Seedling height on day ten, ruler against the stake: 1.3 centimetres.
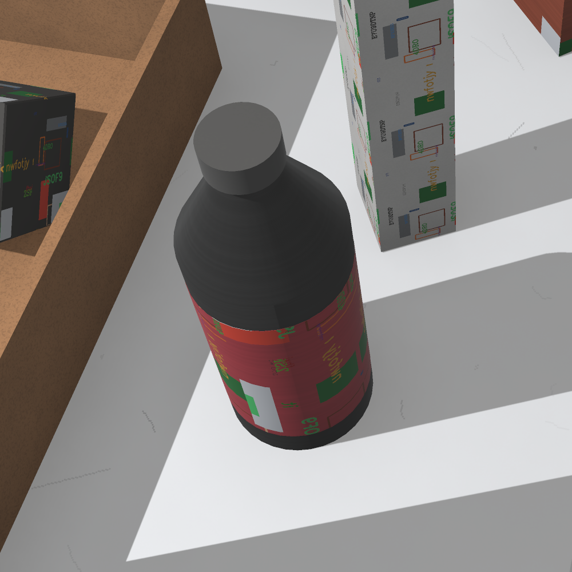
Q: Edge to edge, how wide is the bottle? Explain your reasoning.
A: Distance: about 43.4 cm
Opposite edges: (194, 305), (354, 245)
Apparent size = sqrt((354 - 194)^2 + (305 - 245)^2) = 171 px
Focal length: about 1150 px
Physical size = distance * apparent size / focal length = 43.4 * 171 / 1150 = 6.5 cm
